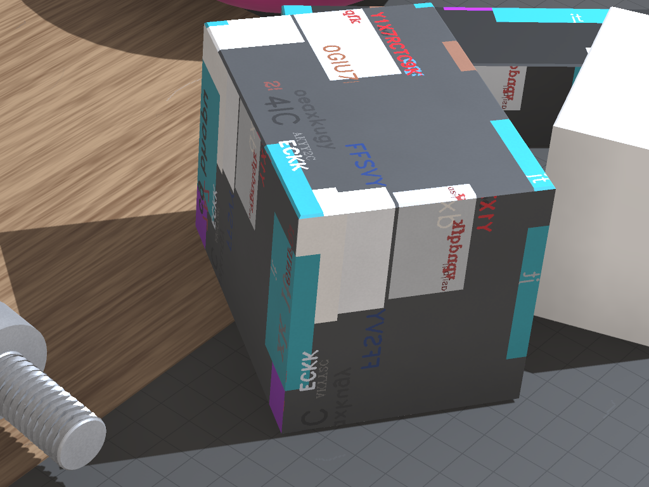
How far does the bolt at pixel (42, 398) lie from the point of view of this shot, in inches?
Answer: 24.3 inches.
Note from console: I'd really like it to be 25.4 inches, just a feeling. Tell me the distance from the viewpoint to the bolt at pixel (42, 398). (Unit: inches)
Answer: 24.3 inches.
